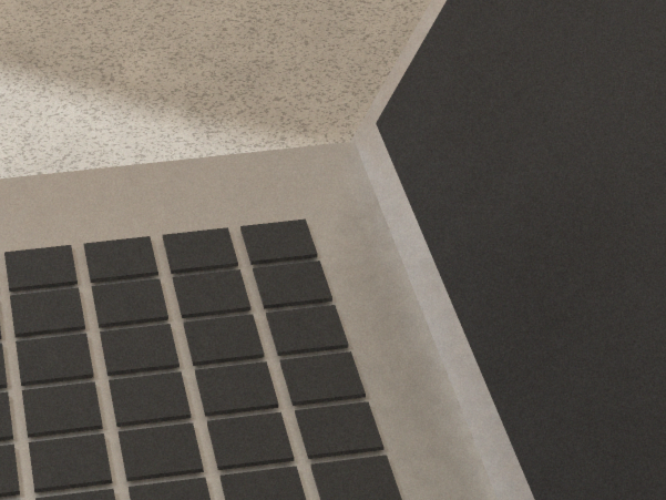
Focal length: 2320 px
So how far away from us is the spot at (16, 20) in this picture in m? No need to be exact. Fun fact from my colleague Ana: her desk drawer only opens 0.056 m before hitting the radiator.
about 0.68 m
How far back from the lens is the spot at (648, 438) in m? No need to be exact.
about 0.43 m
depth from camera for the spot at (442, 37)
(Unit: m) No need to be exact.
about 0.57 m
